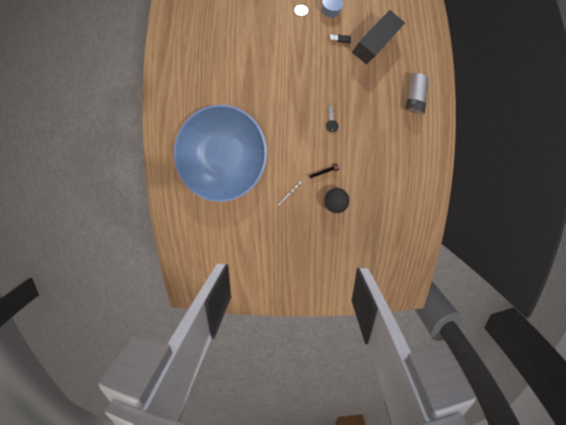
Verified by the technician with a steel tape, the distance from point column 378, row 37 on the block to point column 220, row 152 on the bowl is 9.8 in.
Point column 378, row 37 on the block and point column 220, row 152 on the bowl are 9.8 in apart.
